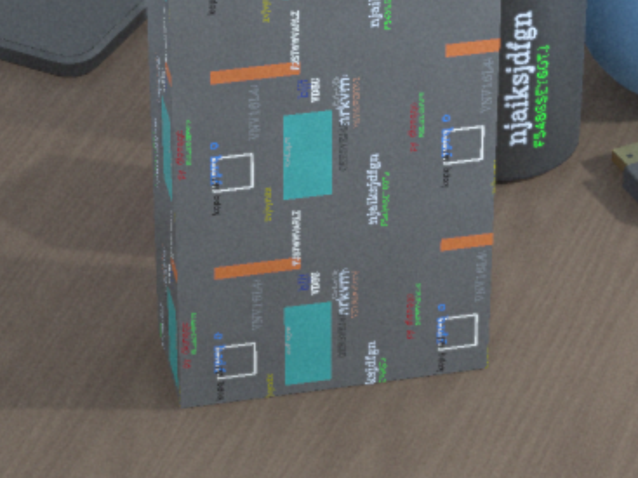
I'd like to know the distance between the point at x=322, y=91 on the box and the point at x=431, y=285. 0.077 m
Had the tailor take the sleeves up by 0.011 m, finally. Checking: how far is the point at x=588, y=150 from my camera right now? 1.082 m
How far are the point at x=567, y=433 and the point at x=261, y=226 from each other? 0.106 m
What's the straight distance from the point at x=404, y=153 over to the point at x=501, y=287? 0.096 m
